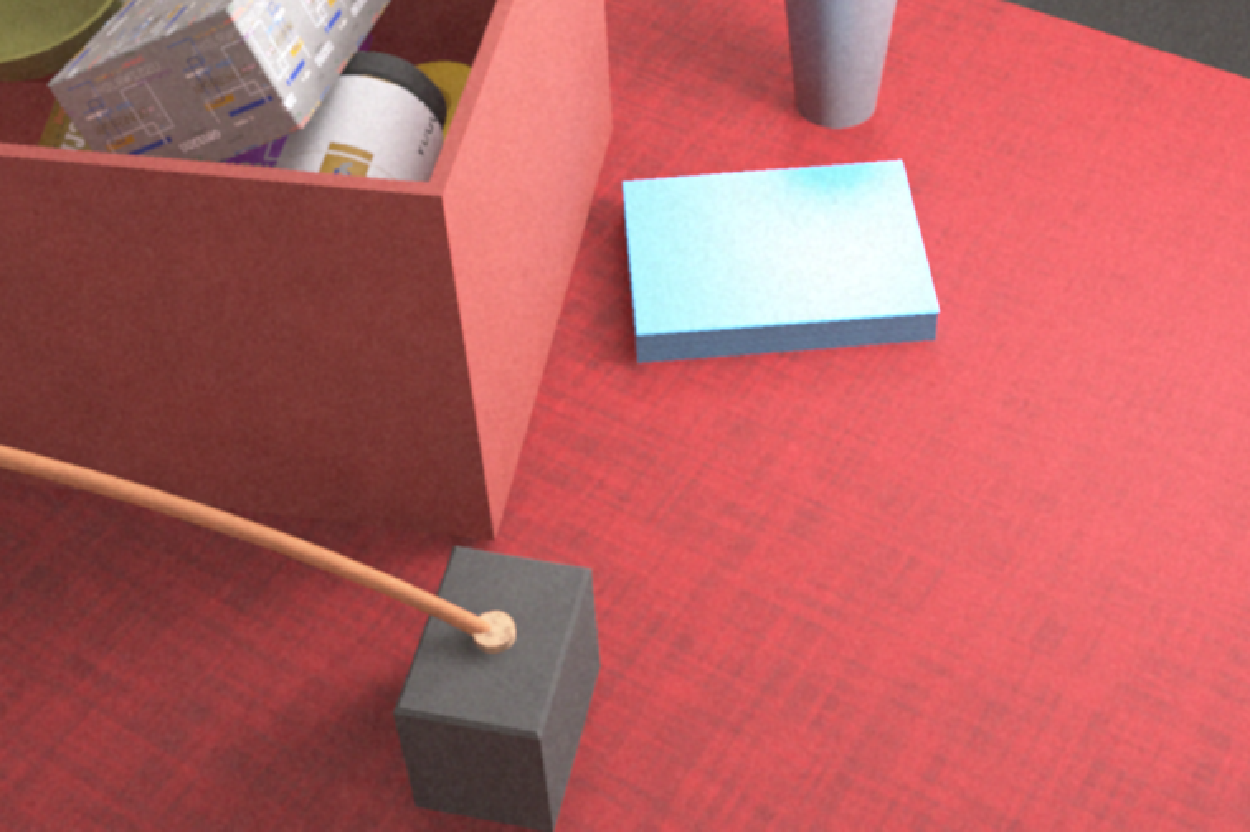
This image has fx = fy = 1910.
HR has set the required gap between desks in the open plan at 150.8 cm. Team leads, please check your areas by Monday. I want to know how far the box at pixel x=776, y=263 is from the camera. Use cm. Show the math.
Actual size ≈ 15.2 cm
Edges: (630, 272), (921, 250)
Apparent size = √((921 − 630)² + (272 − 250)²) = 292 px
Depth = focal length × actual size ÷ apparent size = 1910 × 15.2 ÷ 292 = 99.4 cm
